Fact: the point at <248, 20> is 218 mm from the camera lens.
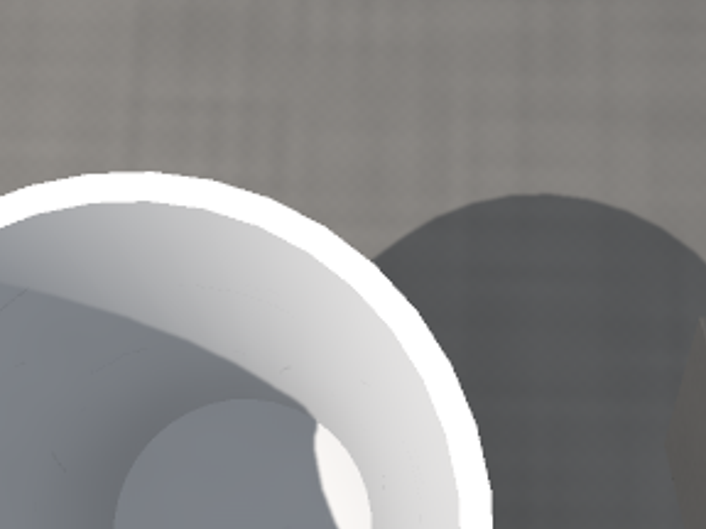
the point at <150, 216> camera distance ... 118 mm
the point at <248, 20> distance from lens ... 218 mm
